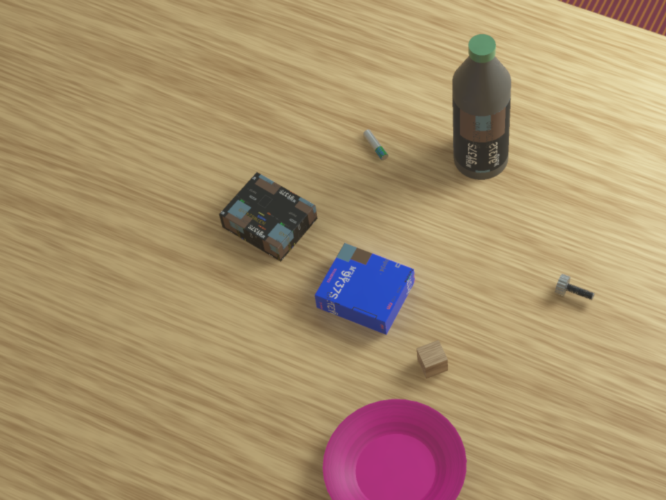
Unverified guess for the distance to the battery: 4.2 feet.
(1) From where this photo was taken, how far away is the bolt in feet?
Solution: Around 5.3 feet.
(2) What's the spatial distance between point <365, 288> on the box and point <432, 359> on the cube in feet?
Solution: Around 0.4 feet.
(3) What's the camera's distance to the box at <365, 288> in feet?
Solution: Around 5.3 feet.
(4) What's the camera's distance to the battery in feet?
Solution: Around 5.7 feet.
